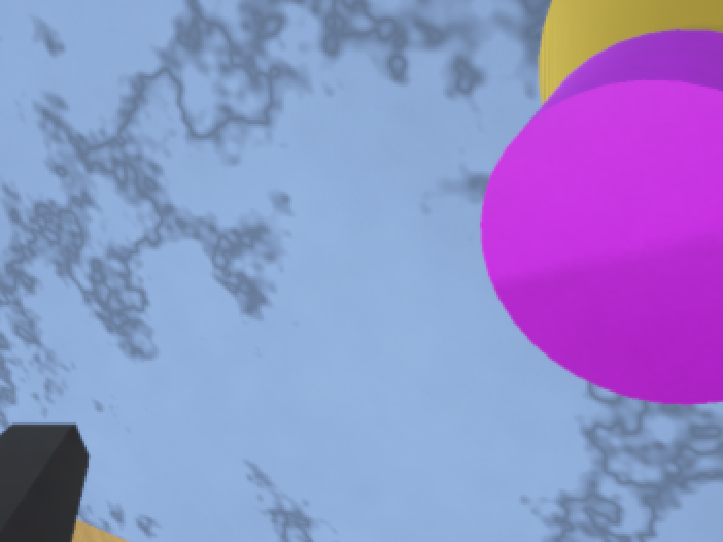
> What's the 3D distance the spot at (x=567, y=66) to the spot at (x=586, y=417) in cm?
19.6 cm
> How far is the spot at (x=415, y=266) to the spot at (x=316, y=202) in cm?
3.7 cm
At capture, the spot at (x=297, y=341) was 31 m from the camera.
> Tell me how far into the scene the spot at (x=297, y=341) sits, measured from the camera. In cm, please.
I think there's been a mix-up: it looks like 31 cm, not 31 m.
